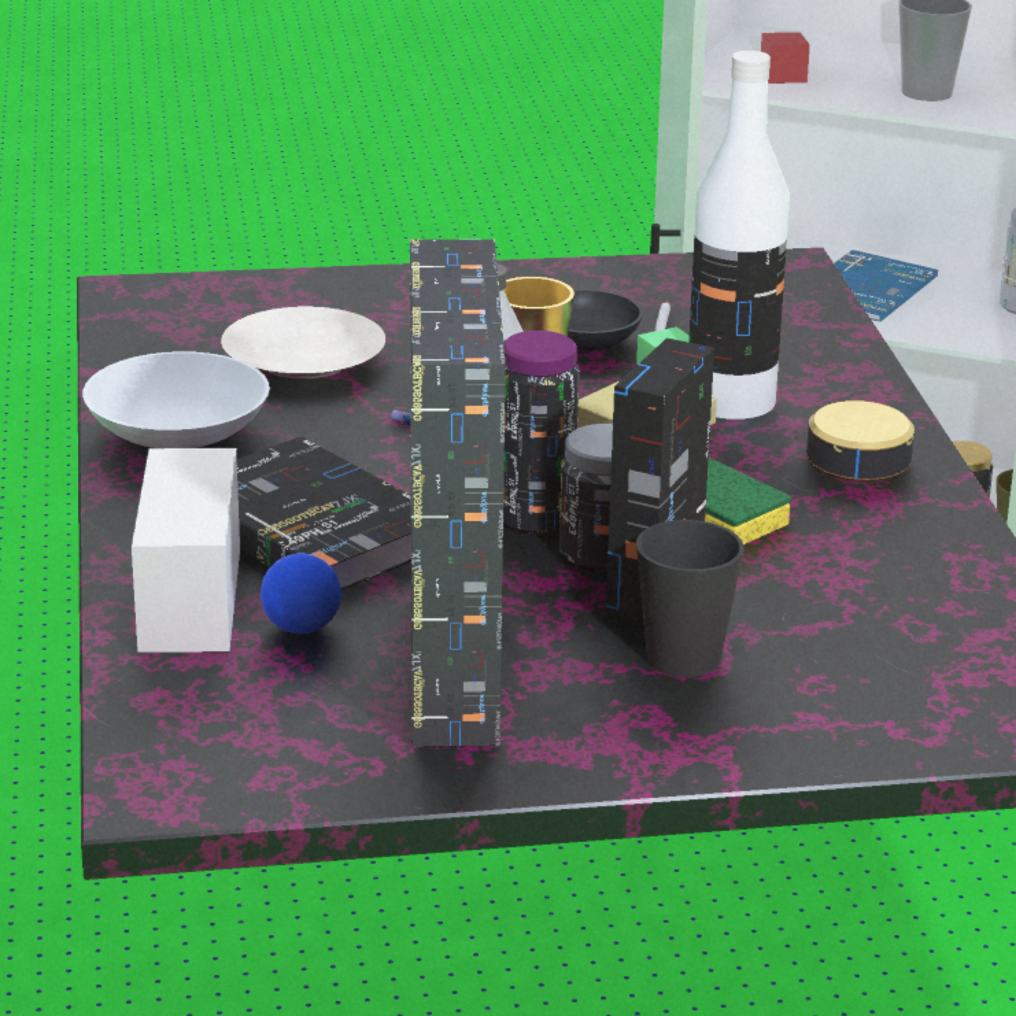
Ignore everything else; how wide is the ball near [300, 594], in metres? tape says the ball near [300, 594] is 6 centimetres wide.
0.06
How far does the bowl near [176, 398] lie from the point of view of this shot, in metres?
2.37
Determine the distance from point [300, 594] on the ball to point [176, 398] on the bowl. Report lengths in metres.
0.45
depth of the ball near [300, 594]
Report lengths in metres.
1.99
